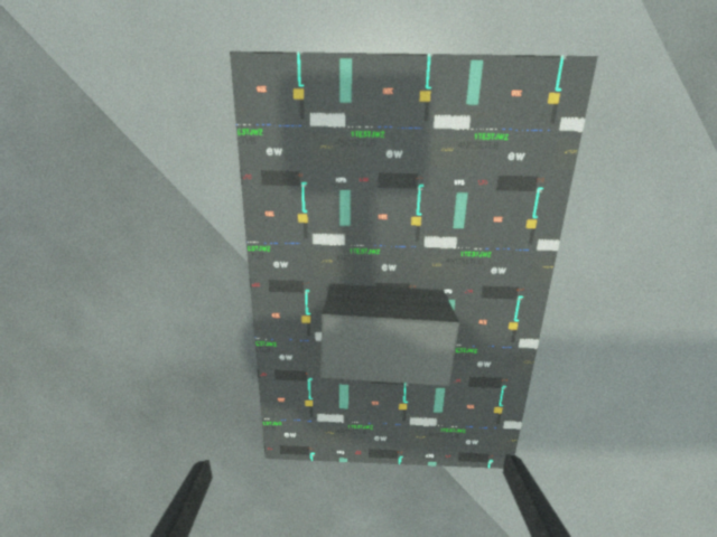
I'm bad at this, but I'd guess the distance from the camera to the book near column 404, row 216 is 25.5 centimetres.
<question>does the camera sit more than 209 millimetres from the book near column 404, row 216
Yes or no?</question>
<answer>no</answer>
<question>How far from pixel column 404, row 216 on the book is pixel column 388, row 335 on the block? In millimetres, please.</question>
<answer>approx. 54 millimetres</answer>
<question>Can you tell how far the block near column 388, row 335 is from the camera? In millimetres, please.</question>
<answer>approx. 148 millimetres</answer>
